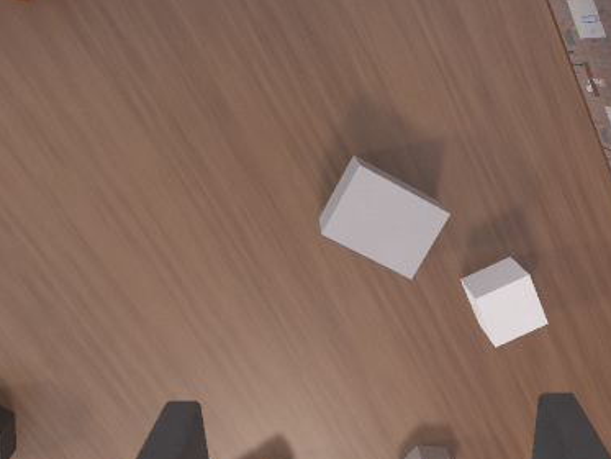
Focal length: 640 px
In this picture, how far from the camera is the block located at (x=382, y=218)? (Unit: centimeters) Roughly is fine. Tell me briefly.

I'd estimate 25 centimeters.

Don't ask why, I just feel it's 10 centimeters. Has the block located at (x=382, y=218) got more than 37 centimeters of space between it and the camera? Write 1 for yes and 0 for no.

0

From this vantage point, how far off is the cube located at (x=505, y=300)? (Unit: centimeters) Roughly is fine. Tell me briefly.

About 26 centimeters from the camera.

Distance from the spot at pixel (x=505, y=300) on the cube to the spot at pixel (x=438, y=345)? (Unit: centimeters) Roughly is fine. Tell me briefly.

It's about 5 centimeters.

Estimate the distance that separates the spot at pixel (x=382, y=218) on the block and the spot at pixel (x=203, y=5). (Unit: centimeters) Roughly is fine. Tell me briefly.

Just about 11 centimeters.

